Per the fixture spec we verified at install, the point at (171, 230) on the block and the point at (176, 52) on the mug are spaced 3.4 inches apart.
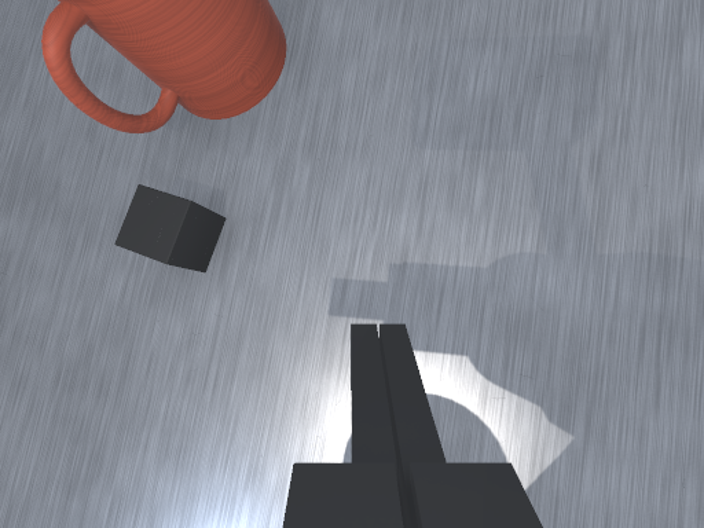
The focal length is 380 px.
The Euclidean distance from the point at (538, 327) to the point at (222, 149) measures 8.2 inches.
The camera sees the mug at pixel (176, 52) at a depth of 7.3 inches.
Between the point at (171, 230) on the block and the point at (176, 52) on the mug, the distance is 3.4 inches.
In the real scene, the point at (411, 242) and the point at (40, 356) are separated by 9.7 inches, point to point.
